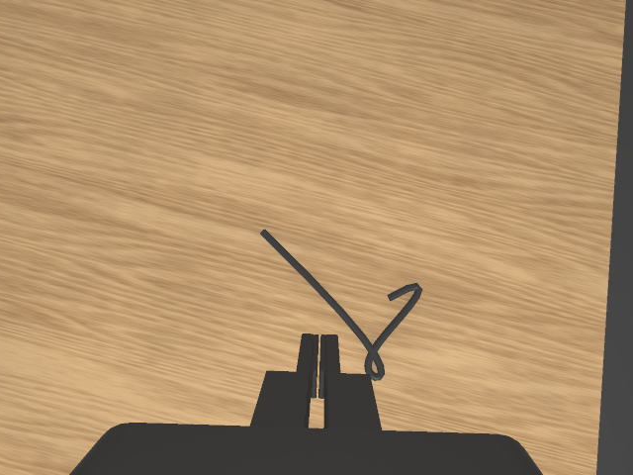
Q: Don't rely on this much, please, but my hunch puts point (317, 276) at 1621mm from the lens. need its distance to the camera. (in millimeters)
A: 261mm
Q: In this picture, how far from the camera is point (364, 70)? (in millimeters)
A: 299mm
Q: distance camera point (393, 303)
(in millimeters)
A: 256mm
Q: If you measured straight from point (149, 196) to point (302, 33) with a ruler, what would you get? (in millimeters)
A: 192mm
